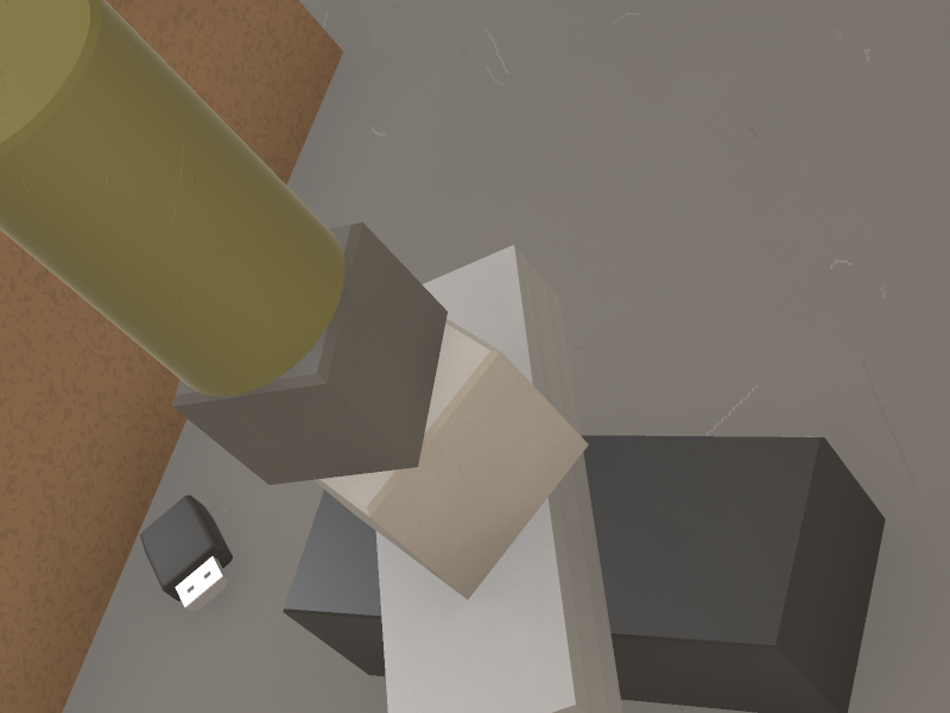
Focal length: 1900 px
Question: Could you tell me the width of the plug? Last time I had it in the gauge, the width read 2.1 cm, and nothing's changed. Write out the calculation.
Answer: Real size ≈ 2.1 cm (as stated)
Answer: 2.1 cm
